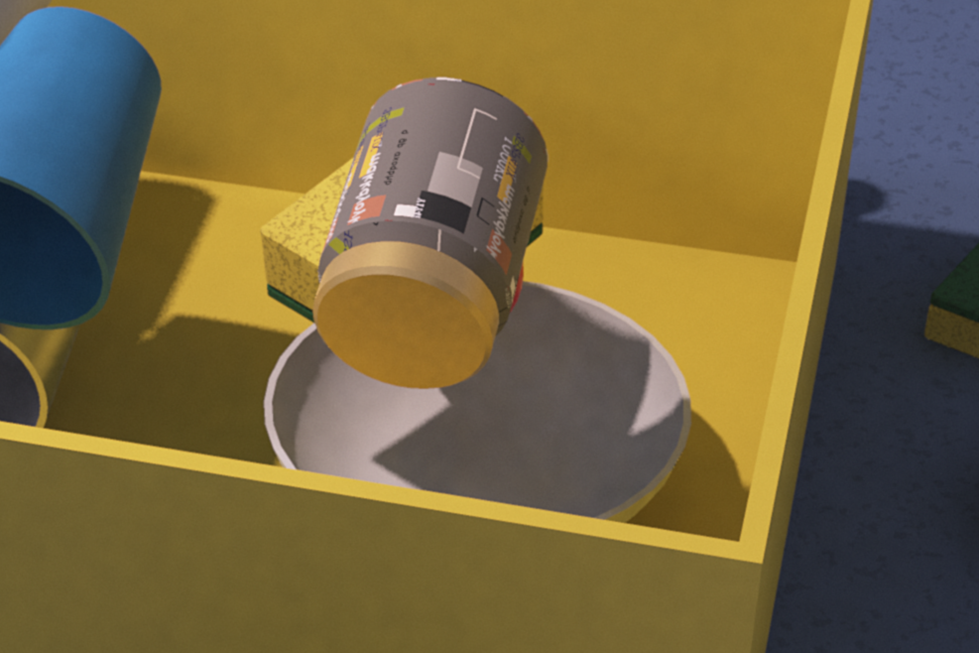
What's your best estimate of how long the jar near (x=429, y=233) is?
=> Roughly 4.3 in.
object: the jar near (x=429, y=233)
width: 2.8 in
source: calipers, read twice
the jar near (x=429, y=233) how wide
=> 2.8 in wide.
